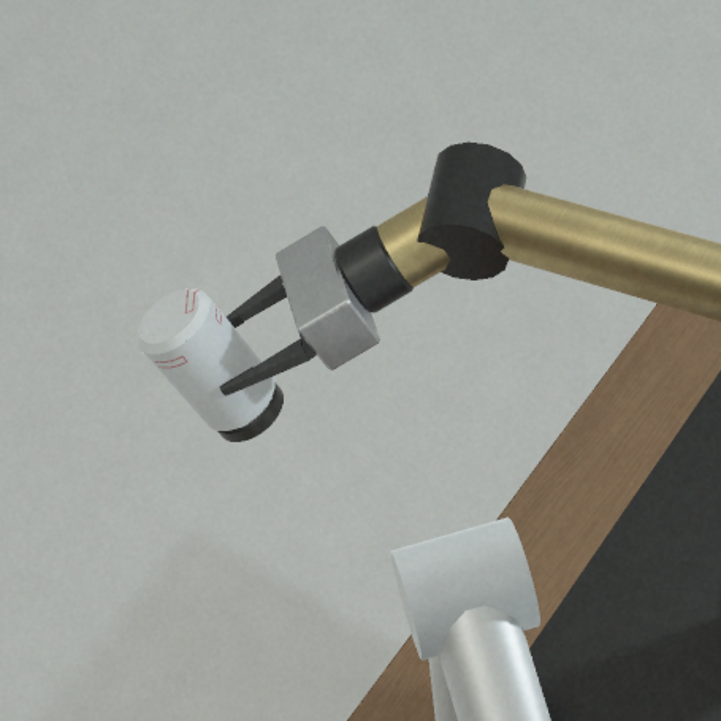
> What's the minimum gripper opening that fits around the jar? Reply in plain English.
About 0.06 metres across.
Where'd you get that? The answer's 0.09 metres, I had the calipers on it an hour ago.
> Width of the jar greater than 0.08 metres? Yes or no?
Yes
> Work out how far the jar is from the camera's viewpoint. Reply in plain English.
2.6 metres from the camera.
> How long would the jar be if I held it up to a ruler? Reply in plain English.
It's 0.19 metres long.
